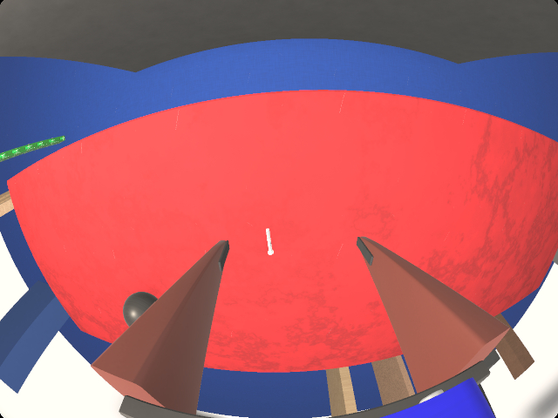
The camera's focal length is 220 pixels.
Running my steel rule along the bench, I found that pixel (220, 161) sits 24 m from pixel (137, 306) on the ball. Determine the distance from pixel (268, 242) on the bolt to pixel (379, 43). Around 101.4 cm.
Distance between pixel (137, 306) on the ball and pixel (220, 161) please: 24 m can't be right. It looks like about 23.7 cm.
